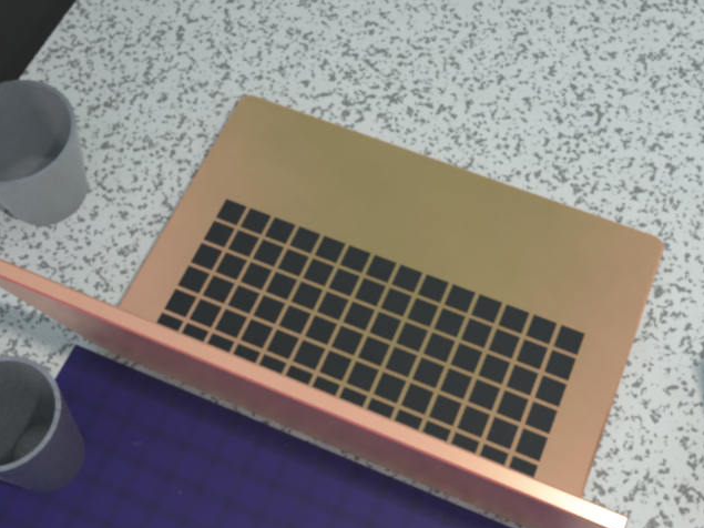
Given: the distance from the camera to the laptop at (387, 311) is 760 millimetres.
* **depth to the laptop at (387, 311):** 760 millimetres
